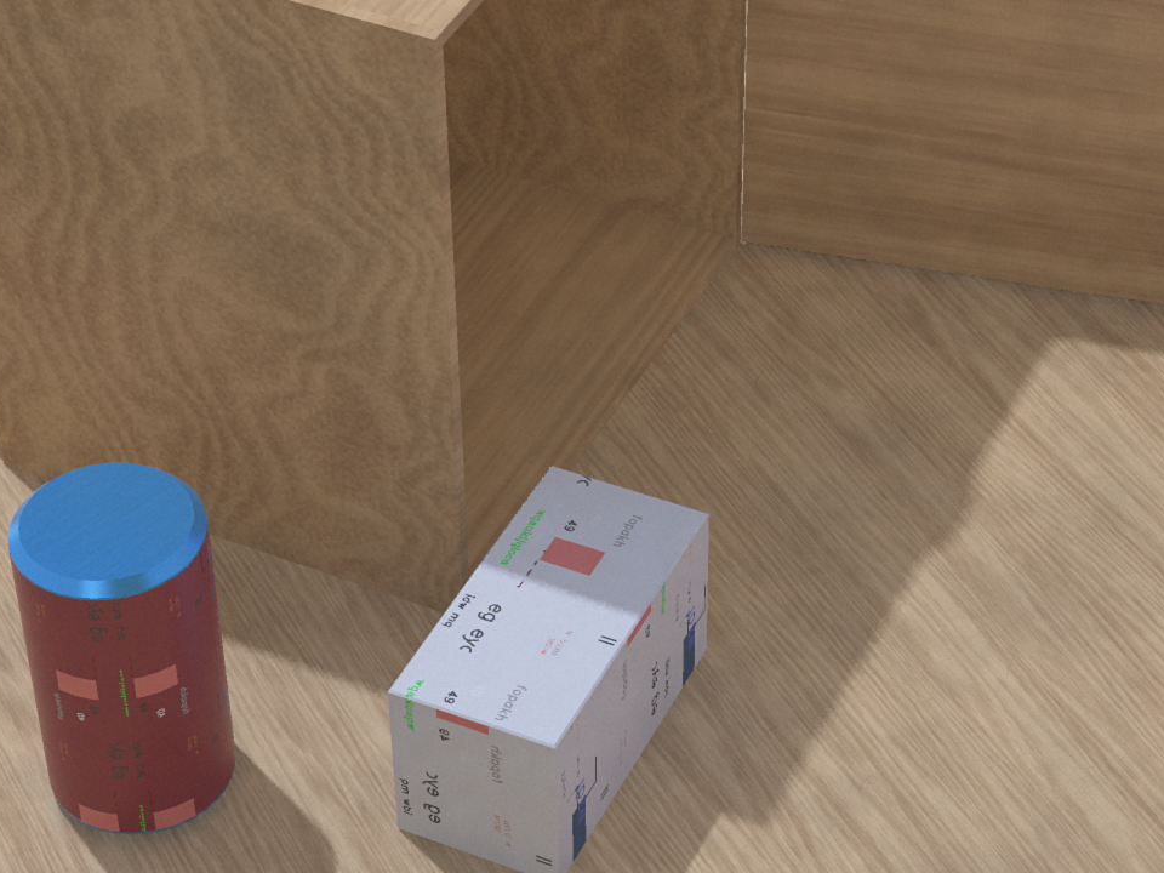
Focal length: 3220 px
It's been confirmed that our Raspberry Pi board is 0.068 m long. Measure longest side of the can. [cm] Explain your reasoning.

Depth ≈ 110.0 cm
Opposite edges: (96, 465), (157, 831)
Apparent size = √((157 - 96)² + (831 - 465)²) = 371 px
Physical size = depth · apparent size / focal length = 110.0 · 371 / 3220 = 12.7 cm
